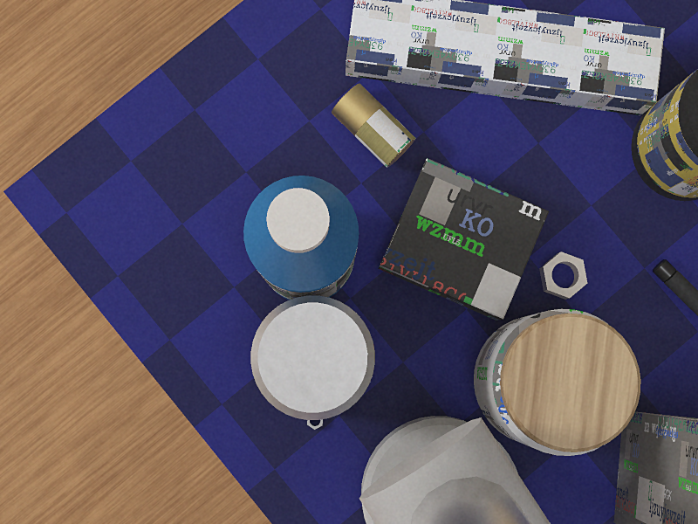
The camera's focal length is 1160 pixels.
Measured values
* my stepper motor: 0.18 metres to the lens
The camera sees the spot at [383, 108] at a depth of 0.72 metres.
